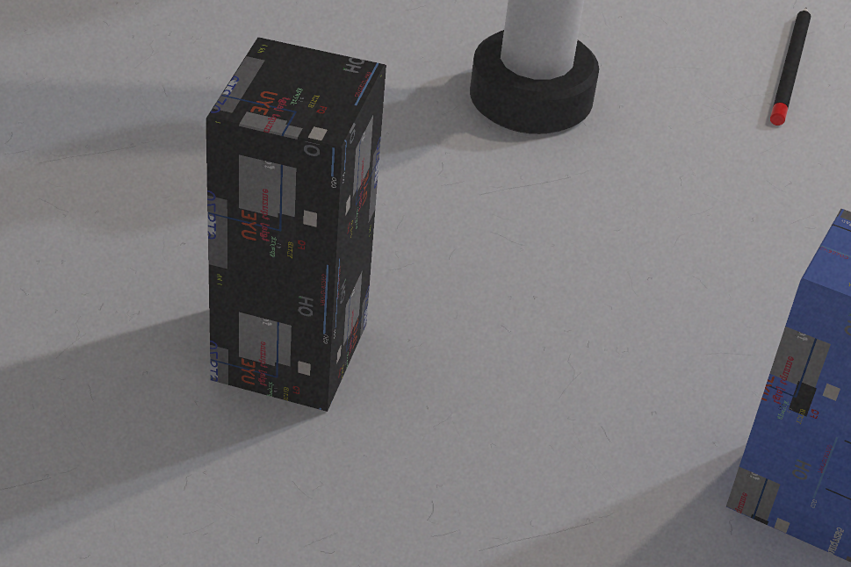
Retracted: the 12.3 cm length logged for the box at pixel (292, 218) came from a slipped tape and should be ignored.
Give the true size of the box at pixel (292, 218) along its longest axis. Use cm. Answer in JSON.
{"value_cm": 19.8}
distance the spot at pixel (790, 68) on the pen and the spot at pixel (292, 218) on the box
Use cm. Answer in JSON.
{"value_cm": 48.9}
